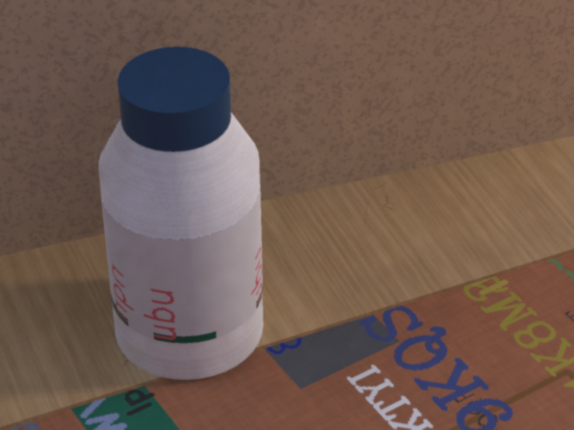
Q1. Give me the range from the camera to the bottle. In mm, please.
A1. 453 millimeters.

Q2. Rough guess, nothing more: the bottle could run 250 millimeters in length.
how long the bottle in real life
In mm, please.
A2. 99 millimeters.

